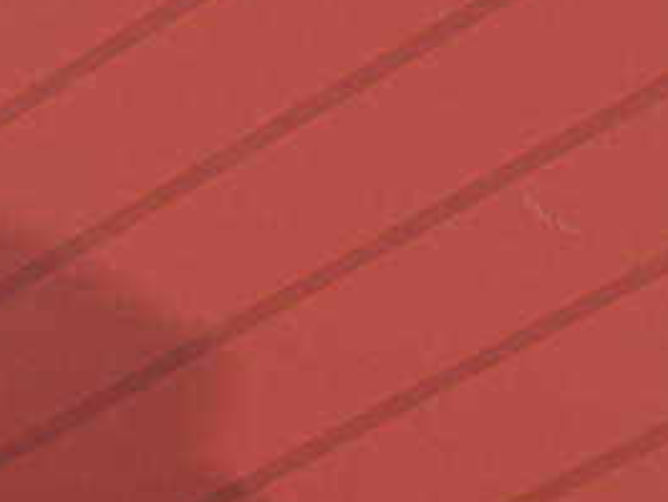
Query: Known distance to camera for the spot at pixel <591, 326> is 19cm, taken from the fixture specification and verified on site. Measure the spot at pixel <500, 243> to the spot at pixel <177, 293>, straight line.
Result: 4.6cm.
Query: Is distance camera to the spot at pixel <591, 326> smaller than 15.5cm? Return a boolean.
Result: False
